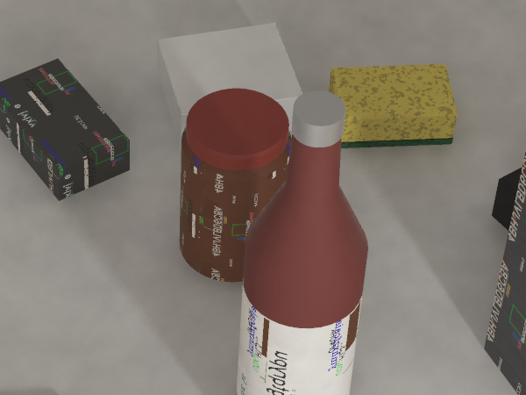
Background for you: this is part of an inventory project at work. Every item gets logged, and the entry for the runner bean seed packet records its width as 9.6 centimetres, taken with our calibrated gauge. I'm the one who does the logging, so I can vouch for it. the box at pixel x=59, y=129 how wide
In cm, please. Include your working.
Depth: about 146.5 cm
Opposite edges: (24, 156), (93, 100)
Span in the image = sqrt((93 - 24)^2 + (156 - 100)^2) = 89 px
Focal length: about 1870 px
Physical span = depth * span in the image / focal length = 146.5 * 89 / 1870 = 7.0 cm
